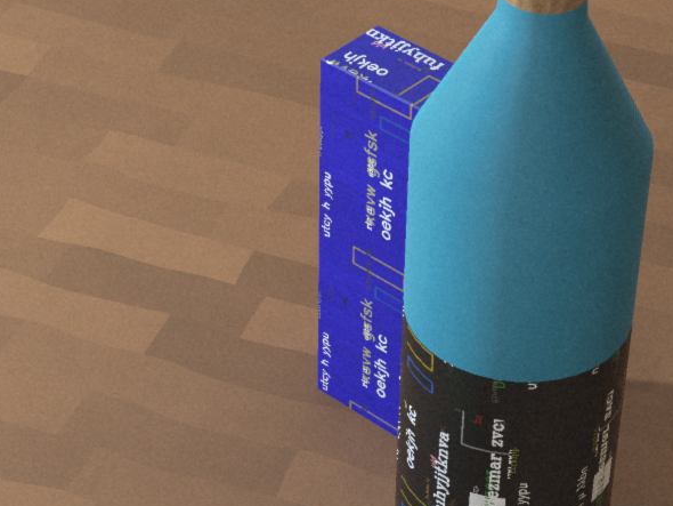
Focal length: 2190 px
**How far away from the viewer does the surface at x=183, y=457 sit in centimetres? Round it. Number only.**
99

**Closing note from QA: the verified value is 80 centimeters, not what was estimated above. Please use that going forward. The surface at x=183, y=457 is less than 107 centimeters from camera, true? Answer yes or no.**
Yes.

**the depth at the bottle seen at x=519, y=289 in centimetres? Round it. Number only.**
63

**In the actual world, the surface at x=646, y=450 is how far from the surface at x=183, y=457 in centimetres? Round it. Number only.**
17

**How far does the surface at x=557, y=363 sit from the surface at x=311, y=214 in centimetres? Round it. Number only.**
29

